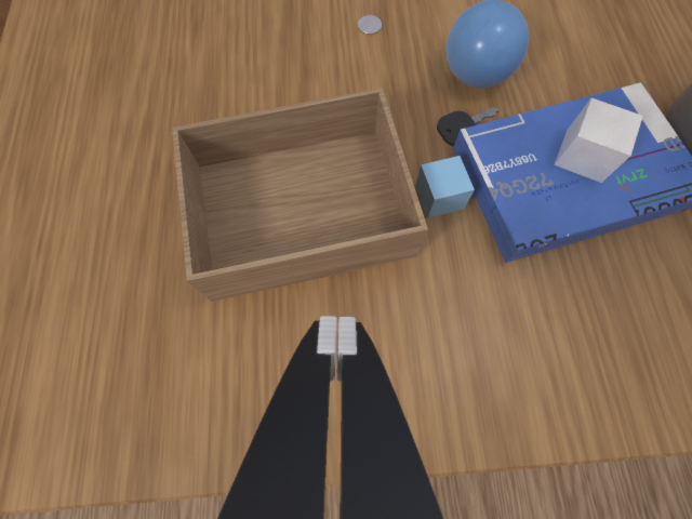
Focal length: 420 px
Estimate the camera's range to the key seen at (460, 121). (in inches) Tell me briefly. It's about 12.2 inches away.
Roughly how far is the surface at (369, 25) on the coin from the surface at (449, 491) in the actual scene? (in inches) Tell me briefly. Estimated: 42.7 inches.
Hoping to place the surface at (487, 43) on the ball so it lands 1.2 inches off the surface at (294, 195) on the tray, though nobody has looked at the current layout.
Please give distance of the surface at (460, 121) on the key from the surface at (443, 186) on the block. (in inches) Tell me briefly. Roughly 3 inches in a straight line.
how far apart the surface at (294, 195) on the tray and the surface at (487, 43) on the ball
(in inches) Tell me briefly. It comes to 6.4 inches.
